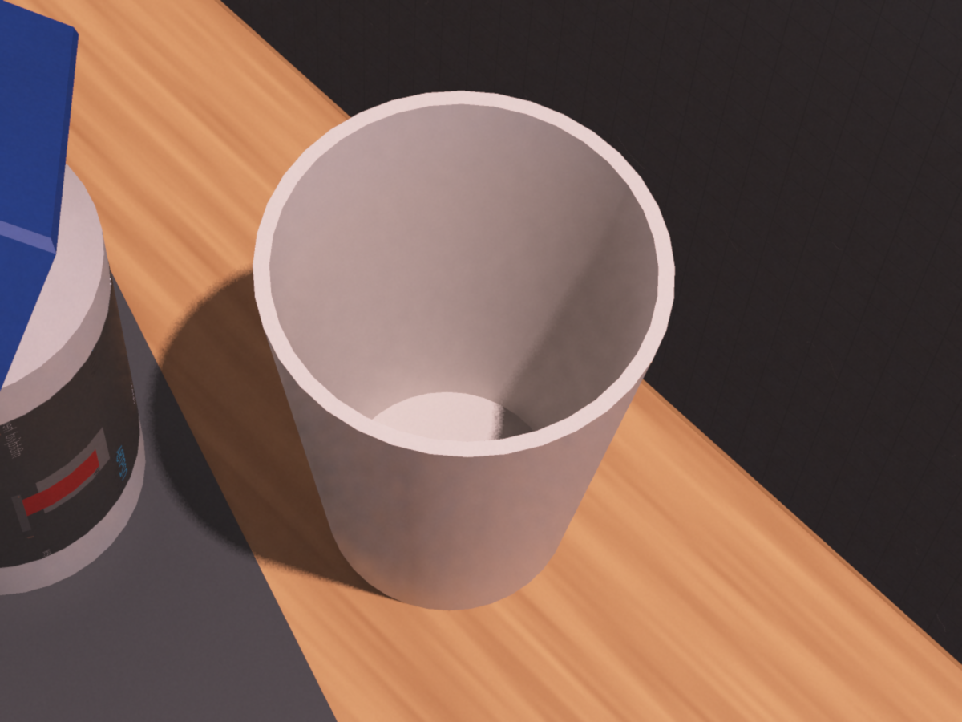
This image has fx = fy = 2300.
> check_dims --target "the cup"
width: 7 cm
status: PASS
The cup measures 7 cm across.
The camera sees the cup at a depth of 47 cm.
